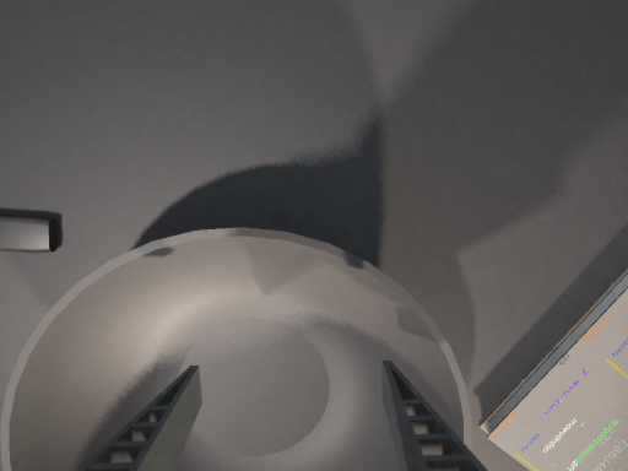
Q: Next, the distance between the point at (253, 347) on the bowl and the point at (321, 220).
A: Roughly 70 mm in a straight line.
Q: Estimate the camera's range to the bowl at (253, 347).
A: Somewhere near 200 mm.
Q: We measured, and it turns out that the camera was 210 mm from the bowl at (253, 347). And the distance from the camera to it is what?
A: That's given as 210 mm.
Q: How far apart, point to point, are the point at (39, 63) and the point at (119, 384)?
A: Straight line: 151 mm.
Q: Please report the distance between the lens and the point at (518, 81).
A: The camera is 197 mm from the point at (518, 81).
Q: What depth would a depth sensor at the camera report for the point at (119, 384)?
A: 197 mm from the camera.
